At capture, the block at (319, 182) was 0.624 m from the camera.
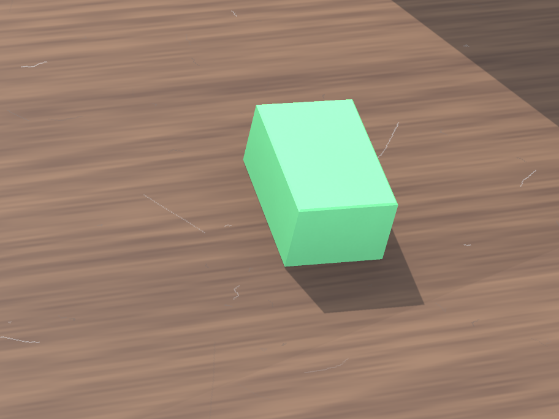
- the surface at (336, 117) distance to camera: 0.64 m.
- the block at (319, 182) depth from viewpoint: 0.624 m.
